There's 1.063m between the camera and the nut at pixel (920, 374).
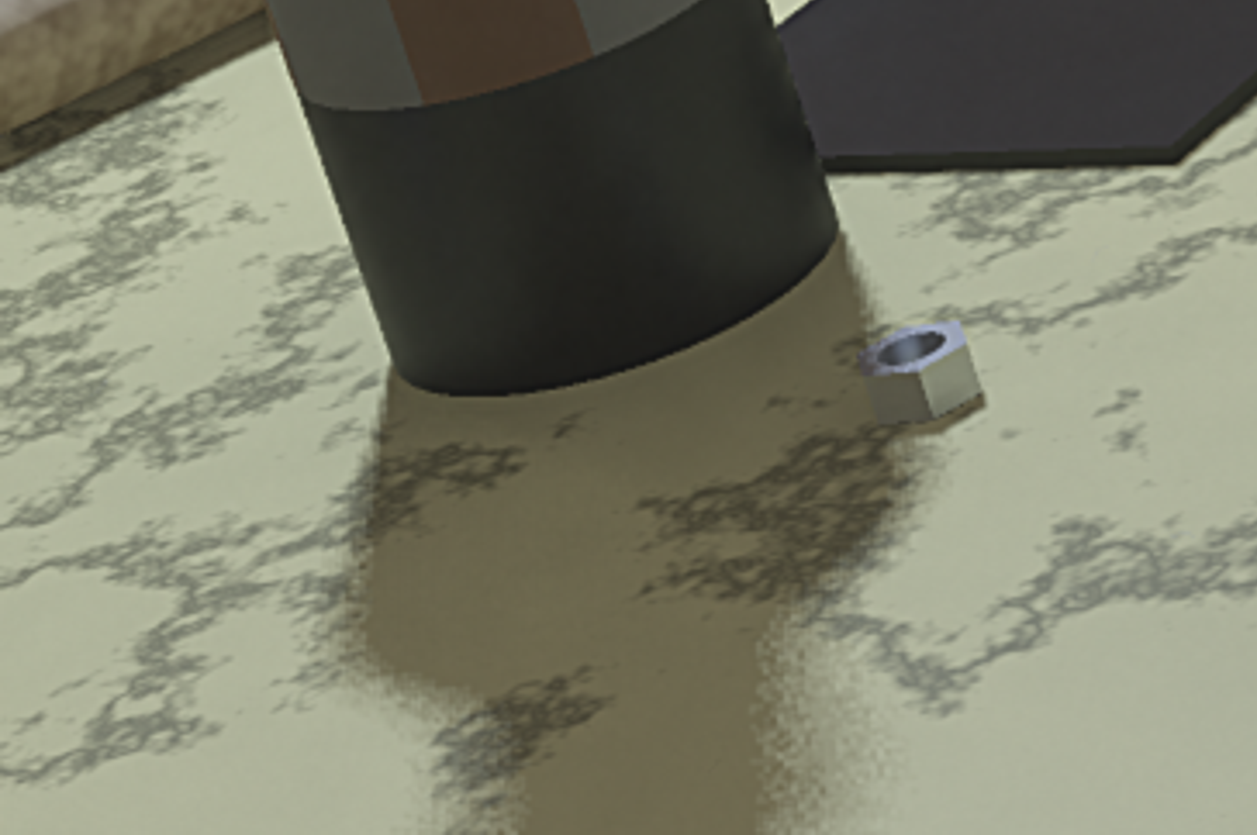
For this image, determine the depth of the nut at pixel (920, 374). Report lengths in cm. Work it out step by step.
Depth: about 106.3 cm (your figure)
There's nothing to calculate: the depth is 106.3 cm.
